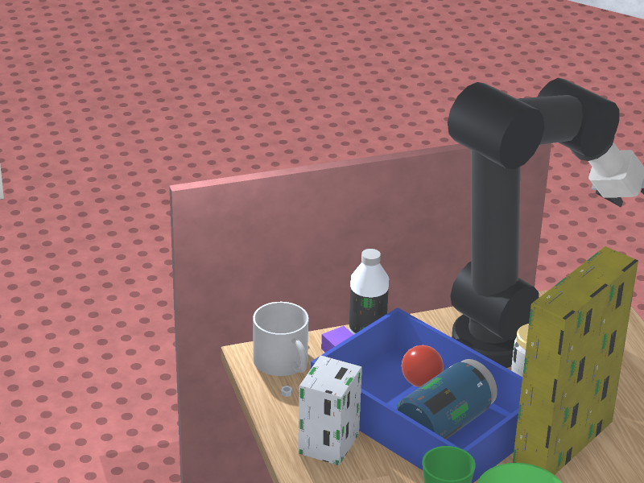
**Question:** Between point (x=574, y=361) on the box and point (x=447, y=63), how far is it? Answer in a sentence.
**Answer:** It's about 2.95 metres.

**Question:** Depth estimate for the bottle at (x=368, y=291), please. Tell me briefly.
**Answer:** 2.48 metres from the camera.

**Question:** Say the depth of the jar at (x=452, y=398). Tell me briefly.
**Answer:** Roughly 2.3 metres from the viewpoint.

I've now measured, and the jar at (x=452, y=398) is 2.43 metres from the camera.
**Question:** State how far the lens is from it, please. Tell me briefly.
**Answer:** Depth: 2.43 metres.

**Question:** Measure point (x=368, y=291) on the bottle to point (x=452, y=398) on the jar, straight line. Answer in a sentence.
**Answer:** It comes to 0.28 metres.

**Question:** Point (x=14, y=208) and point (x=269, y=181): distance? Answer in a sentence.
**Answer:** I get 1.79 metres.

